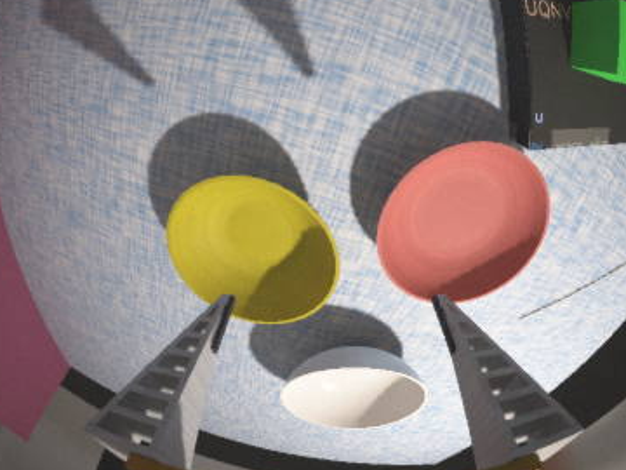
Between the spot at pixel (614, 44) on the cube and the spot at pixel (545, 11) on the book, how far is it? ~5.3 centimetres
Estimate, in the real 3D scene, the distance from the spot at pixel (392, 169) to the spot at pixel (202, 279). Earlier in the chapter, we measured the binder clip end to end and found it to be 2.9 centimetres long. ~18.9 centimetres
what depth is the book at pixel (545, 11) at ~11 centimetres
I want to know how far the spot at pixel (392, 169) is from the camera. ~22 centimetres
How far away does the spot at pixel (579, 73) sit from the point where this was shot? ~12.6 centimetres
